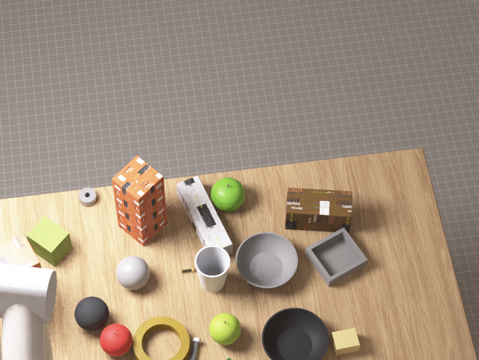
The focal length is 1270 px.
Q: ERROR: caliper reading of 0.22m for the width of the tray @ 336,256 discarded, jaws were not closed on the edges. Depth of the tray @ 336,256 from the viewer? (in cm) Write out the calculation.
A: Actual span ≈ 9.8 cm
Endpoints: (315, 268), (356, 245)
Span in the image = √((356 − 315)² + (268 − 245)²) = 47 px
Depth = focal length × actual span / span in the image = 1270 × 9.8 / 47 = 264.8 cm
